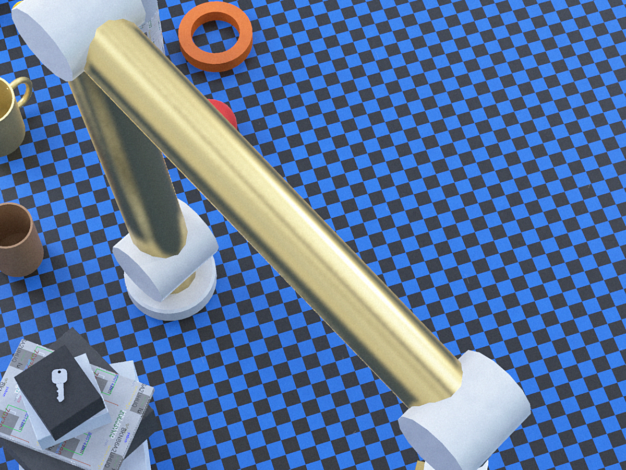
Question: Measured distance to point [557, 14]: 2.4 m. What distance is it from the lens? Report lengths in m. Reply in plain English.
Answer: The camera is 2.4 m from point [557, 14].

